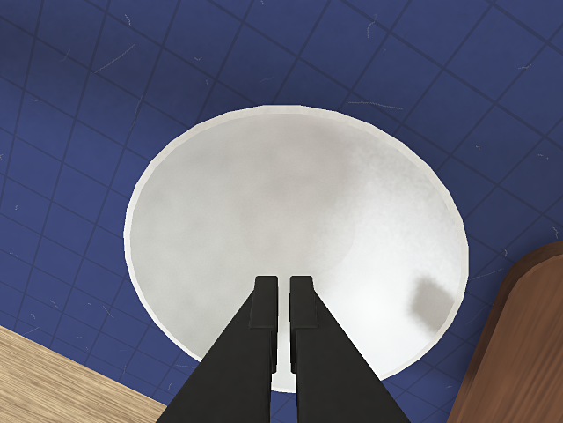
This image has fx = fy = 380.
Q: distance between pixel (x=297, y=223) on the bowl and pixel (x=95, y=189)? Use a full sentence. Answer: The 3D distance between pixel (x=297, y=223) on the bowl and pixel (x=95, y=189) comes to 12.2 cm.
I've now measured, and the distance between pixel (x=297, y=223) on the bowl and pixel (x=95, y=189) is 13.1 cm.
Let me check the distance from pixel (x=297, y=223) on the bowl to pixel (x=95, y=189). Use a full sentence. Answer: The vector from pixel (x=297, y=223) on the bowl to pixel (x=95, y=189) has a length of 13.1 cm.
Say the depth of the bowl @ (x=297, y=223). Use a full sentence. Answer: The bowl @ (x=297, y=223) sits 22.9 cm from the camera.
